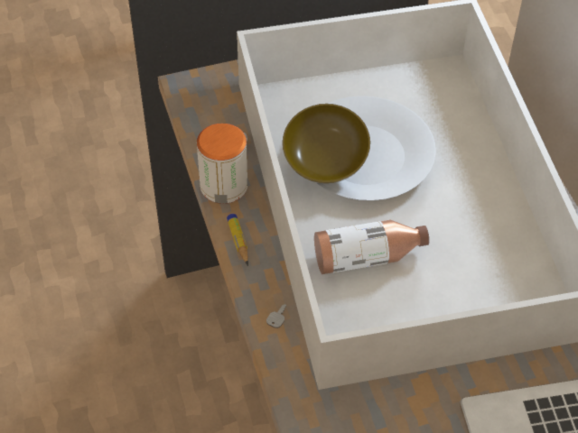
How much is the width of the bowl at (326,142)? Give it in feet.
0.4
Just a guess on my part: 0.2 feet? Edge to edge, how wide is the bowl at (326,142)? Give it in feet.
0.4
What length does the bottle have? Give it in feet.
0.6
